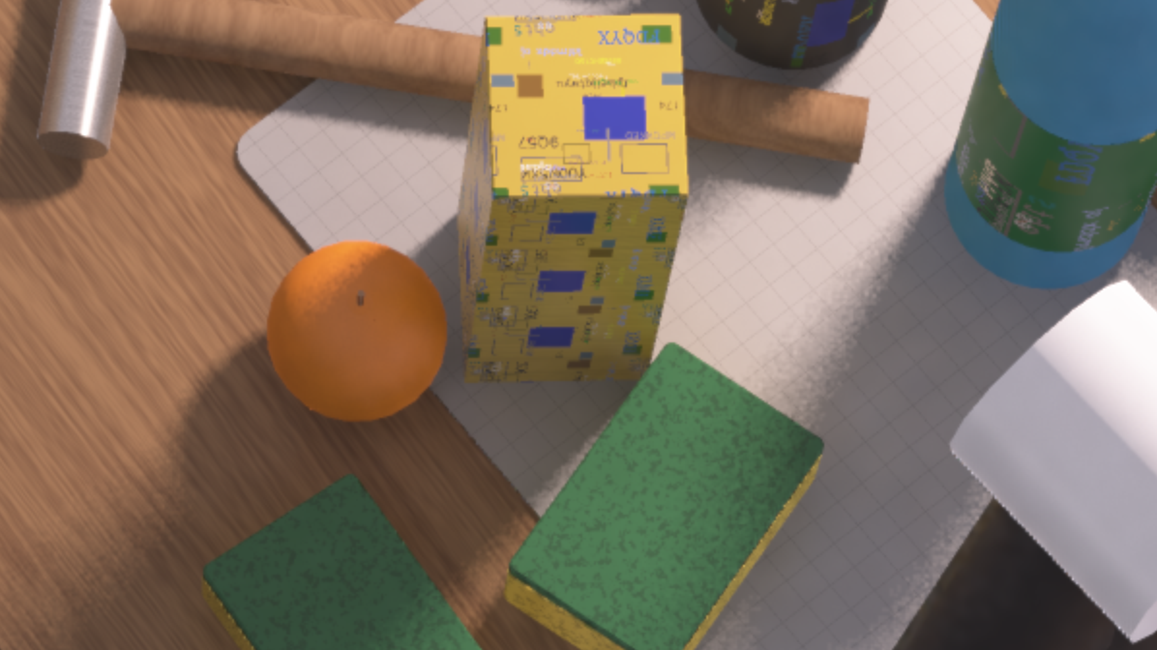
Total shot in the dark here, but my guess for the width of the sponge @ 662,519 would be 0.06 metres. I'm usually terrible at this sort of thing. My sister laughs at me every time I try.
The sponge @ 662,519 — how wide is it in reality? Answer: Just about 0.07 metres.
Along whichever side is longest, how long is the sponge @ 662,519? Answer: 0.11 metres, roughly.
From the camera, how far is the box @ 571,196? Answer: Its depth is about 2.59 metres.
